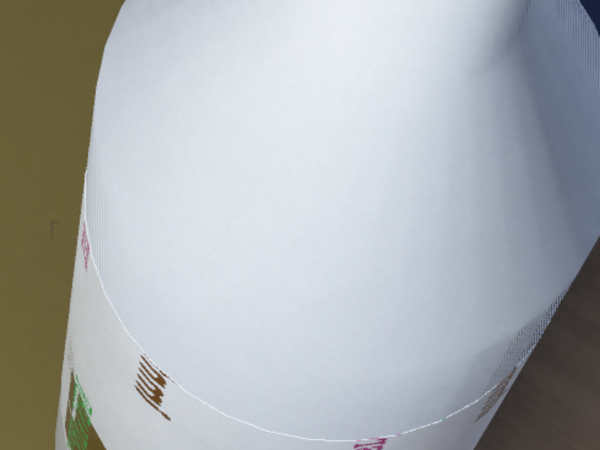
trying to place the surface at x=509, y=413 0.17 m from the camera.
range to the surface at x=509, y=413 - 0.634 m
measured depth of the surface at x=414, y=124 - 0.402 m
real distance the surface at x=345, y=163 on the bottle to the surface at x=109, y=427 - 0.129 m
